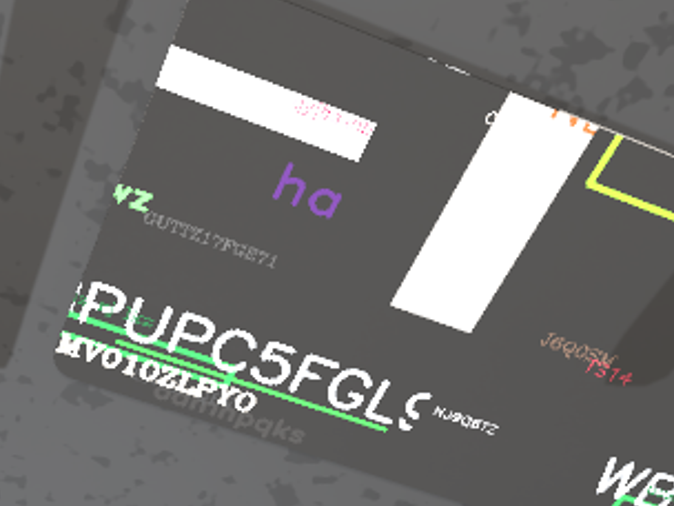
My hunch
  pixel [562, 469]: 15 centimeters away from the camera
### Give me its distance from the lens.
12.6 centimeters.

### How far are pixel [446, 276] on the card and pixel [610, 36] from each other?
3.2 centimeters.

